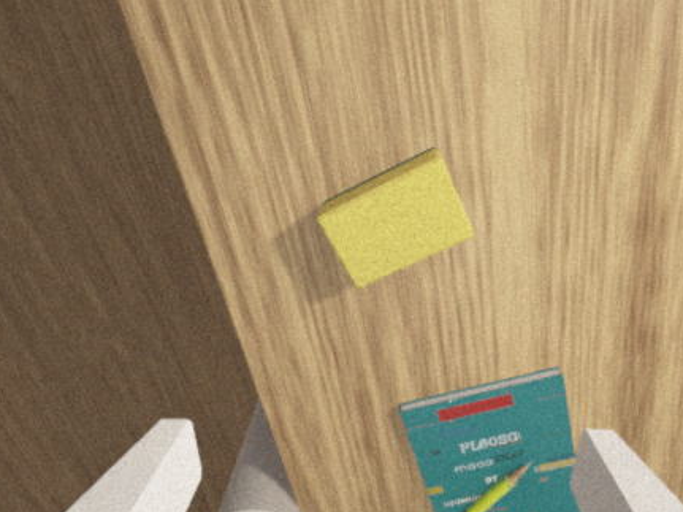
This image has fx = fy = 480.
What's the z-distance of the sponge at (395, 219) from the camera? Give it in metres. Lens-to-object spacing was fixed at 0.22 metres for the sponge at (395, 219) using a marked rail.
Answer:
The camera is 0.22 metres from the sponge at (395, 219).
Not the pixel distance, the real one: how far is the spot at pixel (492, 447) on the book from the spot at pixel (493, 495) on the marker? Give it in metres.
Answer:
I get 0.036 metres.
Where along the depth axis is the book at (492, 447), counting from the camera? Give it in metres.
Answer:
That's 0.292 metres.
